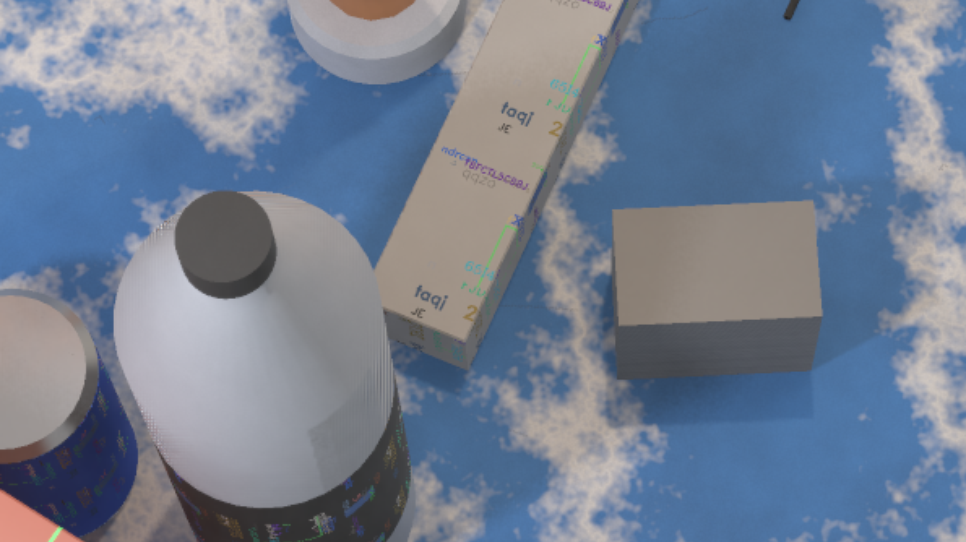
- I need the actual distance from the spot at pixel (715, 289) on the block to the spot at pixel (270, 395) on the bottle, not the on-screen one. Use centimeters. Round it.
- About 25cm
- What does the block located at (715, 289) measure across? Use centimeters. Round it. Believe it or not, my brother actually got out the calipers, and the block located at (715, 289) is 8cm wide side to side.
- 8cm
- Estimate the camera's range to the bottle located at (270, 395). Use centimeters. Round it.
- About 109cm
